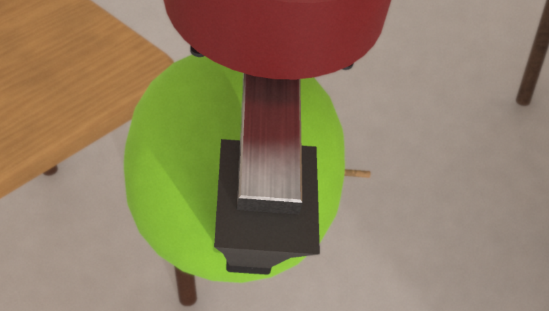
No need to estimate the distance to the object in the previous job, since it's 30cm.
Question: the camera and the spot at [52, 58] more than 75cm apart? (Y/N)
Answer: Y

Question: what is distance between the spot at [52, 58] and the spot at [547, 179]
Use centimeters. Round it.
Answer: 90cm

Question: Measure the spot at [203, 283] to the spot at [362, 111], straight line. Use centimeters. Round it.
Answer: 49cm

